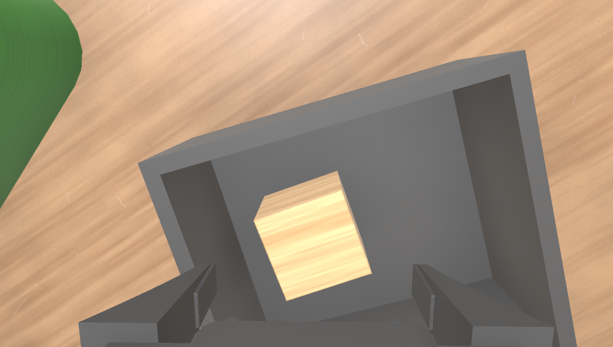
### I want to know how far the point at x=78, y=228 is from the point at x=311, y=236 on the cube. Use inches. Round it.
Straight line: 5 in.

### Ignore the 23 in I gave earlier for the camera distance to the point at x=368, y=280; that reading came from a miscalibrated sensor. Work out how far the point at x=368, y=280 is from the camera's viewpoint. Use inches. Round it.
Depth: 9 in.

